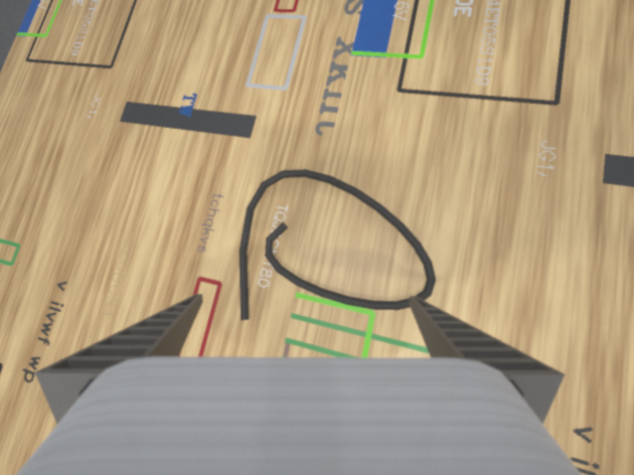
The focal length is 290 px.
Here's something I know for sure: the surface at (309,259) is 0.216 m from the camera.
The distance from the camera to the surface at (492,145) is 0.209 m.
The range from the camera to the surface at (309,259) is 0.216 m.
